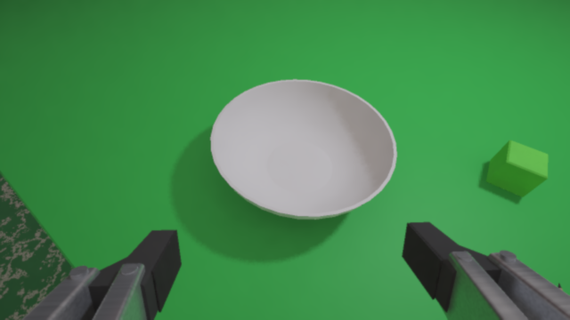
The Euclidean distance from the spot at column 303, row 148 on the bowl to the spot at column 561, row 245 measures 29.7 centimeters.
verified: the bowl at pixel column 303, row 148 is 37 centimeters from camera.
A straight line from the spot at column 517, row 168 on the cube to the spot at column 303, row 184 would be 24.3 centimeters long.
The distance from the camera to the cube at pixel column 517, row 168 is 32 centimeters.
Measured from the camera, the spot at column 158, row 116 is 40.3 centimeters away.
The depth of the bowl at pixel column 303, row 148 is 37 centimeters.
